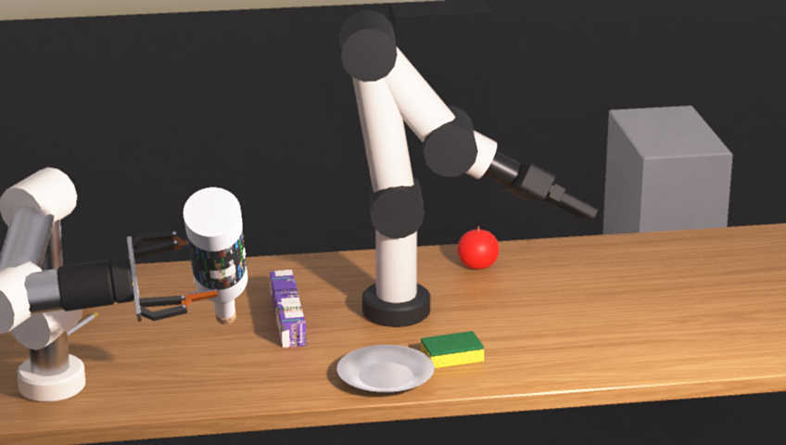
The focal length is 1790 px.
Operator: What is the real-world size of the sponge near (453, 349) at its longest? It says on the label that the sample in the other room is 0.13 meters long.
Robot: 0.09 meters
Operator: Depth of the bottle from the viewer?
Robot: 2.41 meters
